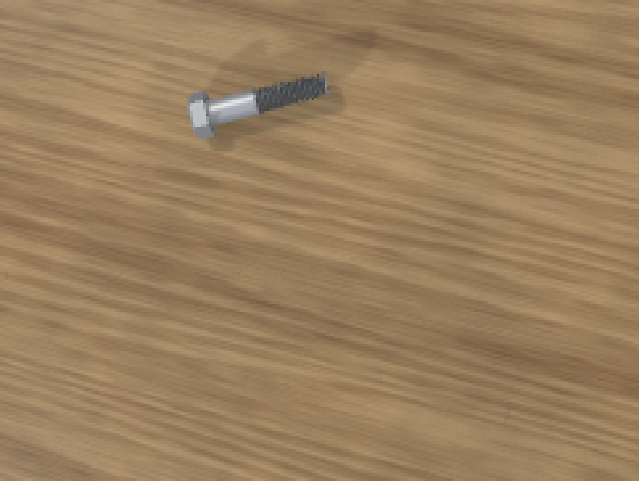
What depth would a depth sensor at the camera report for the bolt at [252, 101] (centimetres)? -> 30.8
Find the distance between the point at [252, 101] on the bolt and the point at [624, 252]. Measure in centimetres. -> 14.9
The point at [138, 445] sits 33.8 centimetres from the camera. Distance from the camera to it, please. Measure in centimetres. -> 33.8
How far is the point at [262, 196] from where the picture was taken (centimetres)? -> 32.4
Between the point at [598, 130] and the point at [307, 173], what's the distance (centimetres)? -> 10.5
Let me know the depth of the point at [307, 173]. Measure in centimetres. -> 32.2
